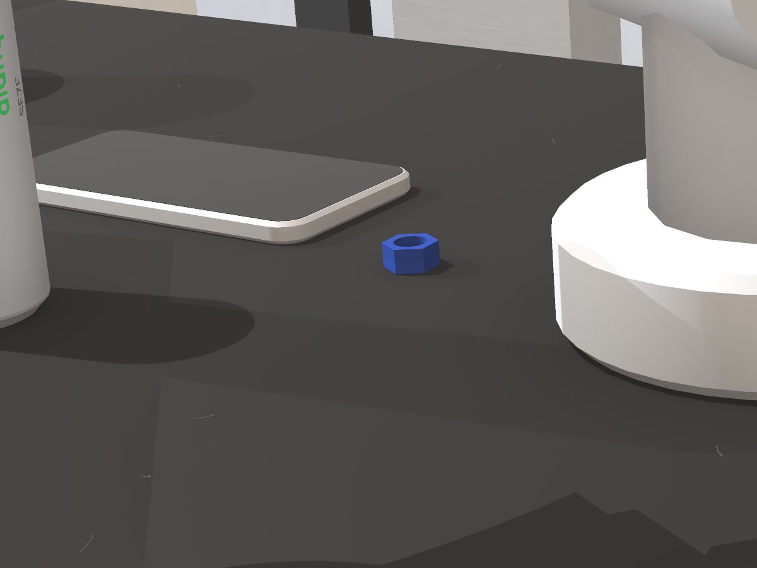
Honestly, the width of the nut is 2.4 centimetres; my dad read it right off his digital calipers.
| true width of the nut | 2.4 centimetres |
